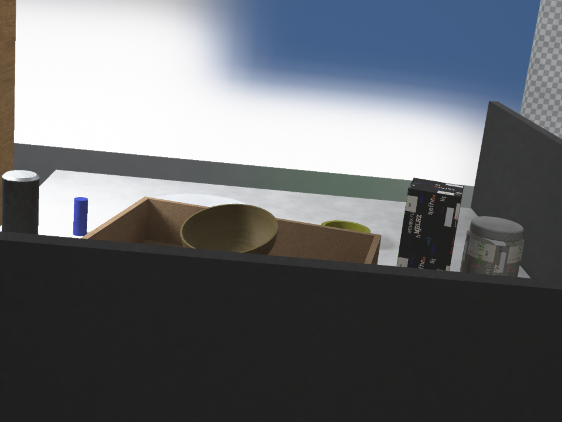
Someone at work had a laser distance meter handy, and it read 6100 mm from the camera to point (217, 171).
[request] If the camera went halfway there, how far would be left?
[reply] 3050 mm
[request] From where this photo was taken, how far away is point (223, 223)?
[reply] About 1454 mm
